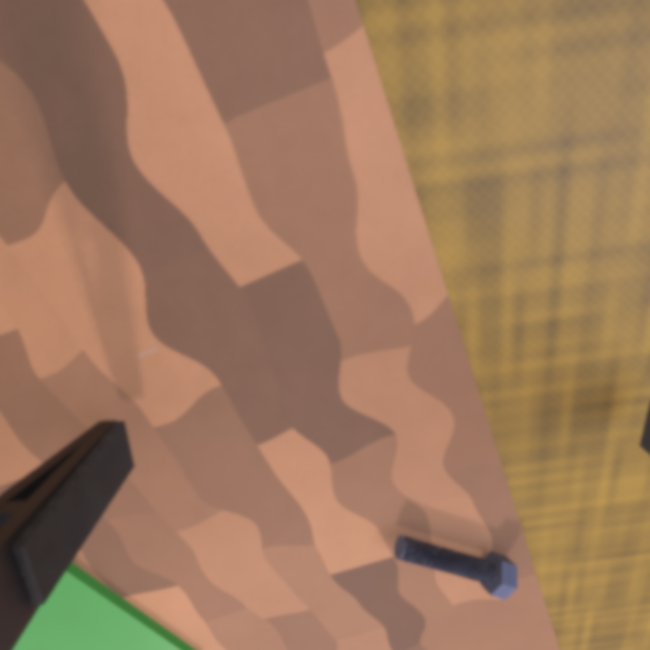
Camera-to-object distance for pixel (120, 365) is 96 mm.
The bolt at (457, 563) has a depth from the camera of 116 mm.
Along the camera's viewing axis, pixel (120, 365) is 96 mm out.
